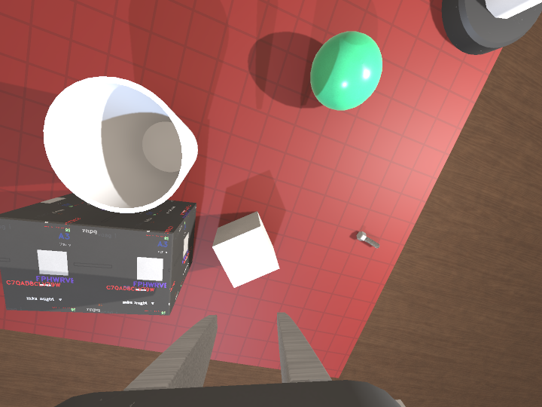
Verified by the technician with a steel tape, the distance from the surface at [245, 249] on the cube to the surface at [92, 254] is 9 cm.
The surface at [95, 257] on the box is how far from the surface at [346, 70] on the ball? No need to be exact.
18 cm
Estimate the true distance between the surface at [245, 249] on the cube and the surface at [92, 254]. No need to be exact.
9 cm
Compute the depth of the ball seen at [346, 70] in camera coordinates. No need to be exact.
14 cm
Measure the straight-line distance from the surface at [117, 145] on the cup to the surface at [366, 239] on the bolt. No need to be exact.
21 cm
